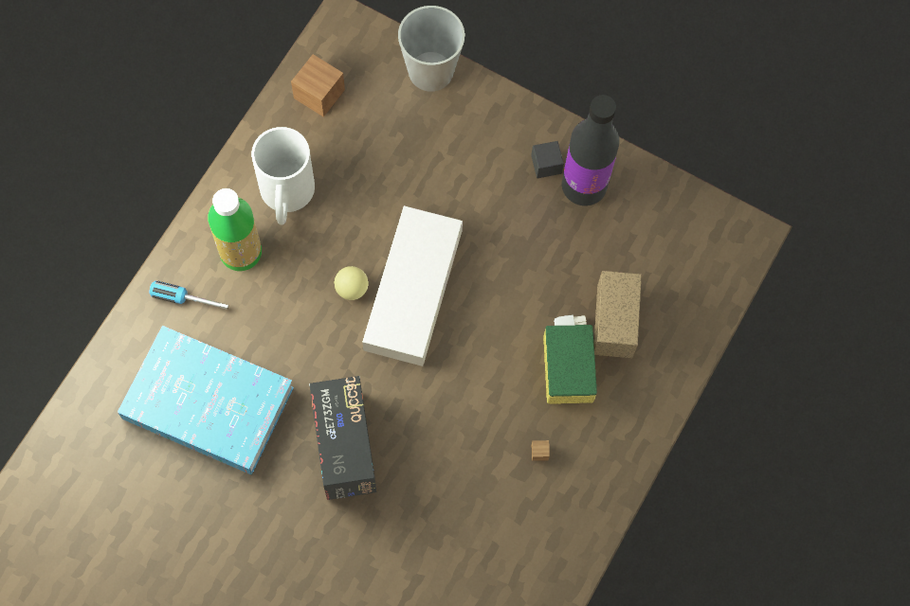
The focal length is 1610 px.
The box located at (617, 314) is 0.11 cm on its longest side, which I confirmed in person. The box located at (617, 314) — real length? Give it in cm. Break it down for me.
0.11 cm can't be right, so I'll go by the picture.
Distance ≈ 200.5 cm
Edges: (614, 356), (620, 272)
Apparent size = √((620 − 614)² + (356 − 272)²) = 84 px
True size = distance × apparent size / focal length = 200.5 × 84 / 1610 = 10.5 cm
